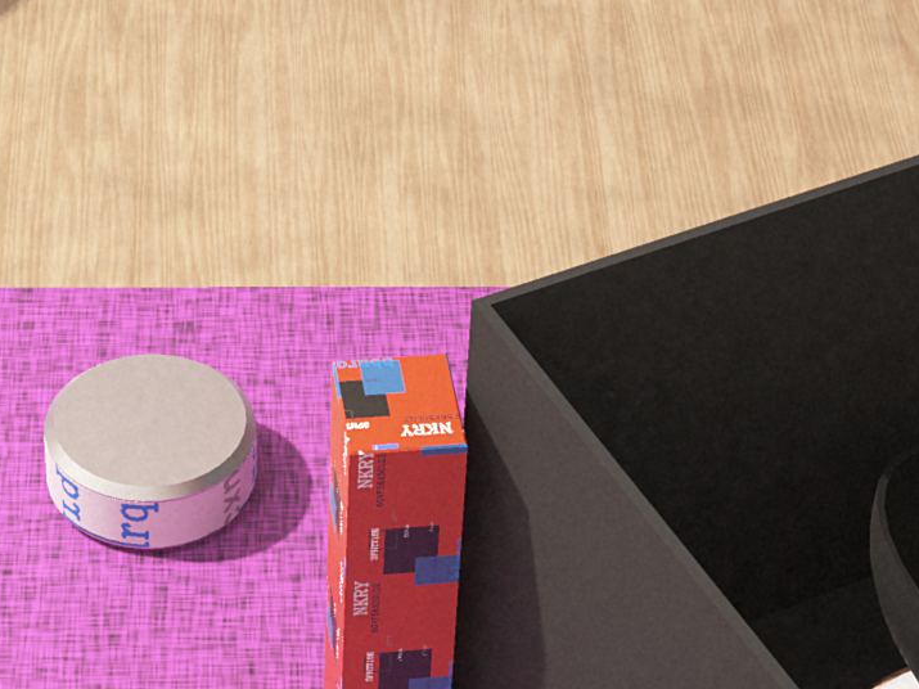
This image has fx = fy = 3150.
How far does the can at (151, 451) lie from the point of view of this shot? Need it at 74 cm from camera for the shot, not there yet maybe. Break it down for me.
Actual size ≈ 8.3 cm
Endpoints: (45, 451), (255, 451)
Size in pixels = 255 - 45 = 210 px
Depth = focal length · actual size / size in pixels = 3150 · 8.3 / 210 = 124.5 cm
